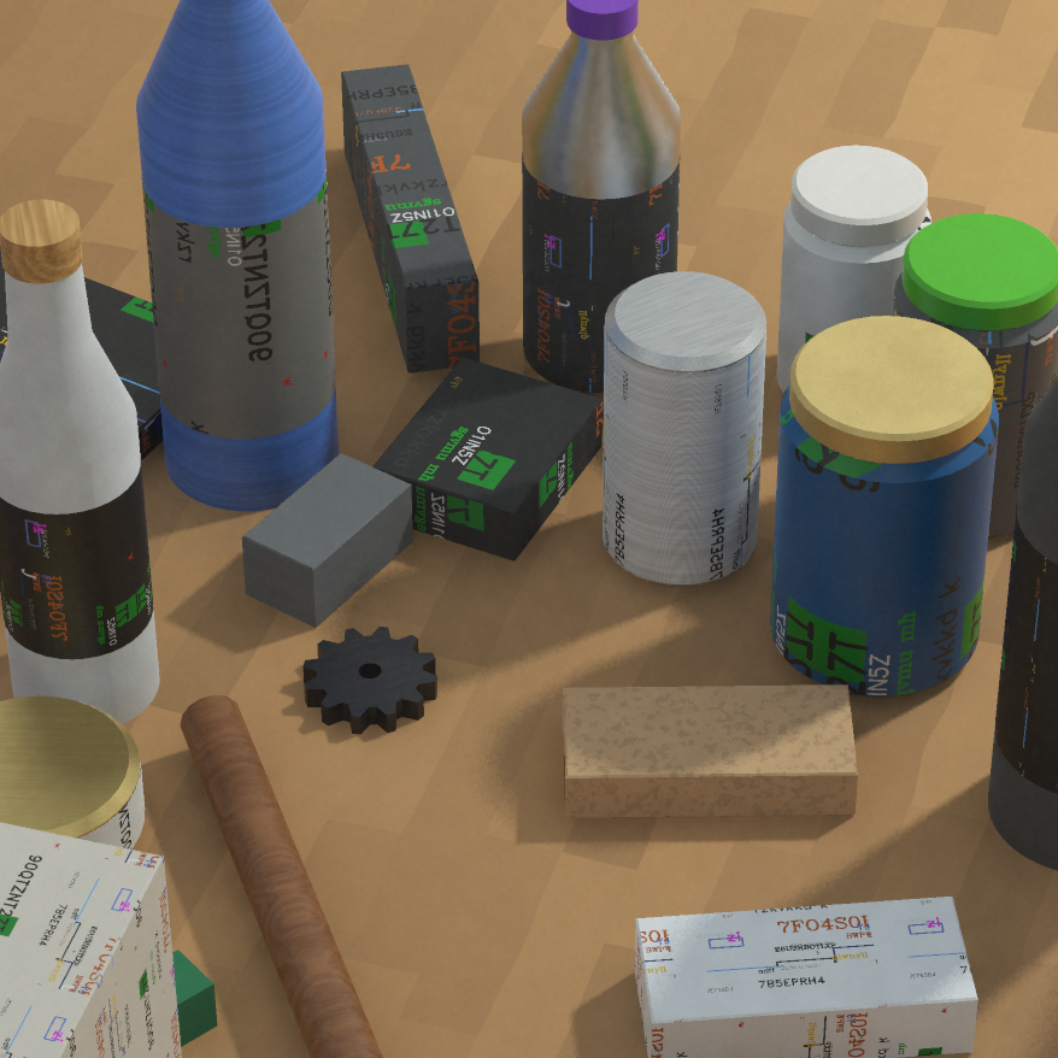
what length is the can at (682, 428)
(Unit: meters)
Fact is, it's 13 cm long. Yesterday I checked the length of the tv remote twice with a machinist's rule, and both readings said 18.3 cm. 0.13 m
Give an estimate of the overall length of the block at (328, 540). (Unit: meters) 0.08 m
